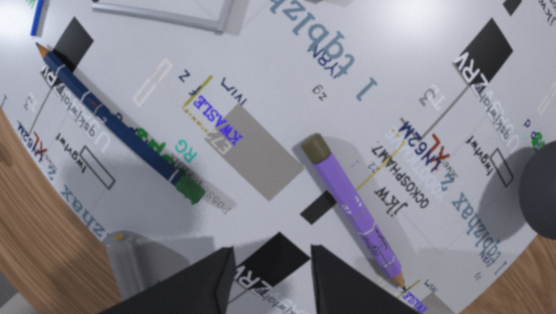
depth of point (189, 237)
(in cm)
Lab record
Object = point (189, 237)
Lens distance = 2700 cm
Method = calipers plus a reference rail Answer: It looks closer to 14.1 cm, so I'd double-check that 2700 cm.
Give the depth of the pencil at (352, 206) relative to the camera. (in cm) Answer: About 12.4 cm.
